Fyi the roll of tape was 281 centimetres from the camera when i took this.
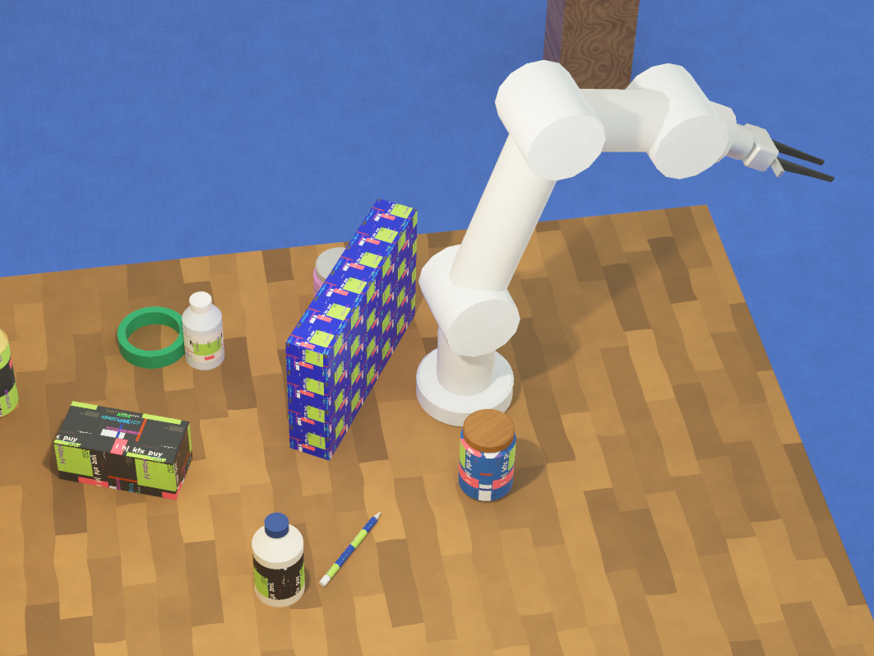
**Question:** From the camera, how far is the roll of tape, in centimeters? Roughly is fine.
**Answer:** The camera is 281 centimetres from the roll of tape.

